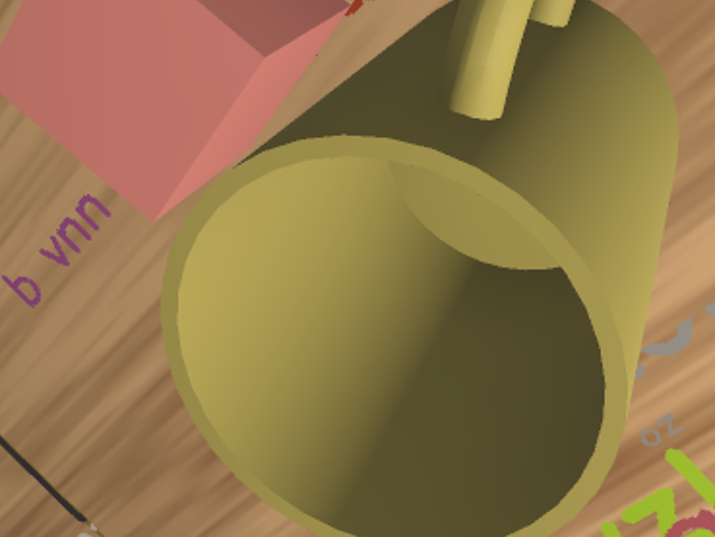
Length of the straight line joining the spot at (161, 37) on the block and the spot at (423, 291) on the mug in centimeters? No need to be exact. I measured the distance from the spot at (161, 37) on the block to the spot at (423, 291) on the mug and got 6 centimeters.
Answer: 6 centimeters
